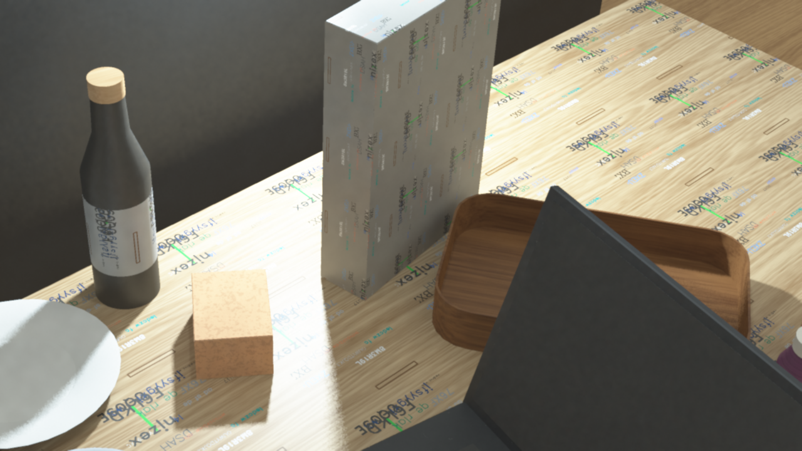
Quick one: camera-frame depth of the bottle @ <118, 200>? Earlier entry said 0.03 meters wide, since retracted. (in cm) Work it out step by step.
Actual size ≈ 5.9 cm
Opposite edges: (82, 191), (151, 184)
Size in the image = √((151 − 82)² + (191 − 184)²) = 69 px
Focal length ≈ 1270 px
Depth = focal length × actual size ÷ size in the image = 1270 × 5.9 ÷ 69 = 108.6 cm
